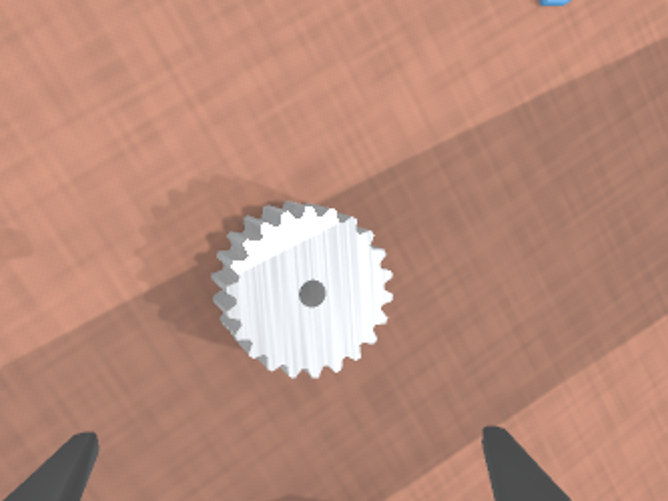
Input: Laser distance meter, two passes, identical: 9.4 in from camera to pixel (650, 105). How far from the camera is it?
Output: 9.4 in
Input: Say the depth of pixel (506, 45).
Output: 8.7 in
